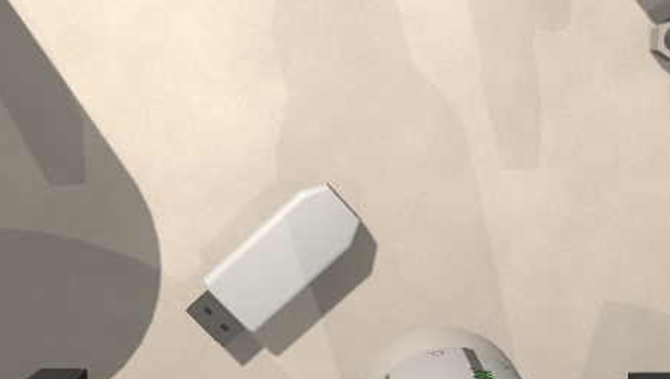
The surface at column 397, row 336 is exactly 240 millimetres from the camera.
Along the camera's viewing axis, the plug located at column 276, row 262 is 224 millimetres out.
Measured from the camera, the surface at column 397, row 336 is 240 millimetres away.
